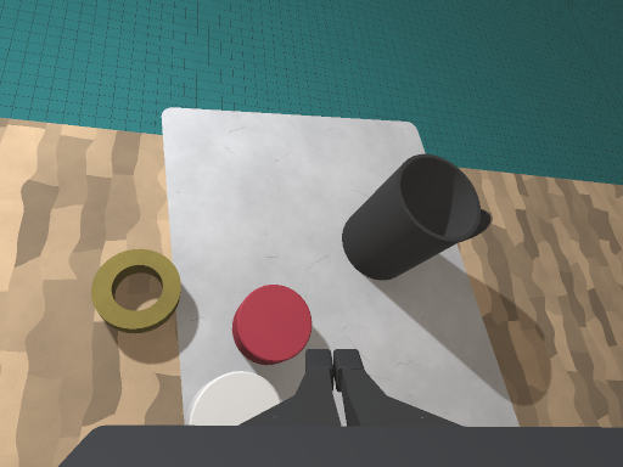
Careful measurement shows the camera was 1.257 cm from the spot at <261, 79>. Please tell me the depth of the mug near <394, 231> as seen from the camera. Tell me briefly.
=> 0.279m or so.
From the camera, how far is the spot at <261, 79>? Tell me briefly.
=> Roughly 1.257m. The 1.257 cm figure must have the wrong number or unit.
